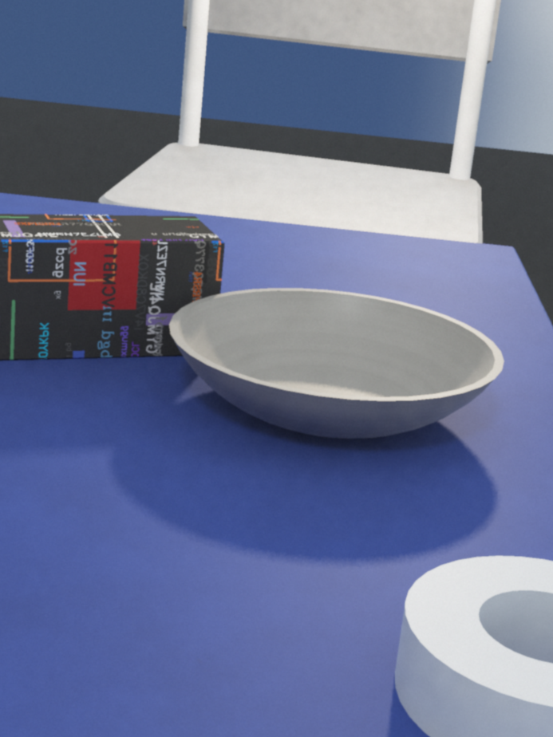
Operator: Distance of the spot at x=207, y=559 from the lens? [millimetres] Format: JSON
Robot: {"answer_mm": 355}
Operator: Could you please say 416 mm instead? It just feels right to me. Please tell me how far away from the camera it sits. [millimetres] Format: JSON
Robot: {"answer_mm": 355}
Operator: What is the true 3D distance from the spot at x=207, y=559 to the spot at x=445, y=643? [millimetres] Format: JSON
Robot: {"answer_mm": 86}
